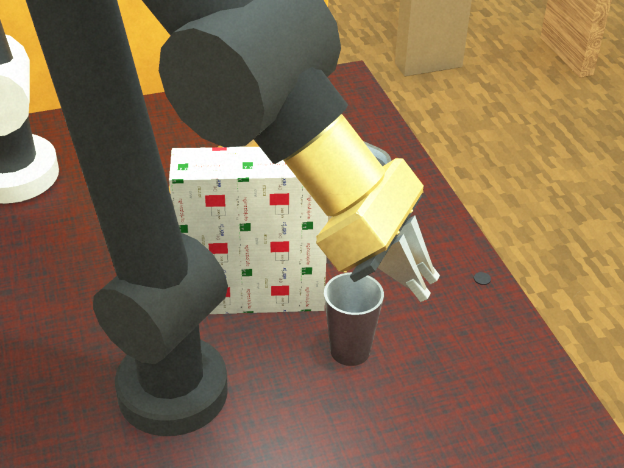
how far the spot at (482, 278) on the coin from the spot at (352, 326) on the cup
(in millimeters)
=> 242 millimeters
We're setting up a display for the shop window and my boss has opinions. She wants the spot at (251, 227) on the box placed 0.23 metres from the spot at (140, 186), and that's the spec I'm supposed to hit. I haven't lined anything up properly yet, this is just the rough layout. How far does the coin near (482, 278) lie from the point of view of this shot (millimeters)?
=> 1215 millimeters
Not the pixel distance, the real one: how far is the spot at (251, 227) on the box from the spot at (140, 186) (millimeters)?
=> 235 millimeters
